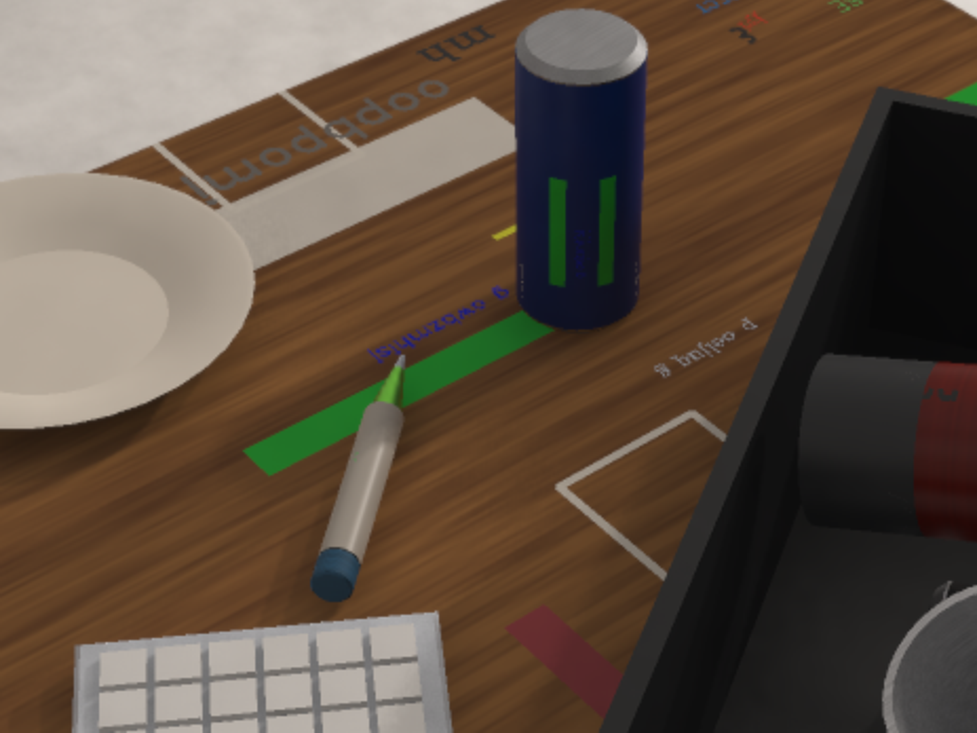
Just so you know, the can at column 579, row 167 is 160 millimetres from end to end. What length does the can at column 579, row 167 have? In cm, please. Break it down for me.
True size ≈ 16.0 cm (as stated)
No estimate is needed, so the answer is 16.0 cm.
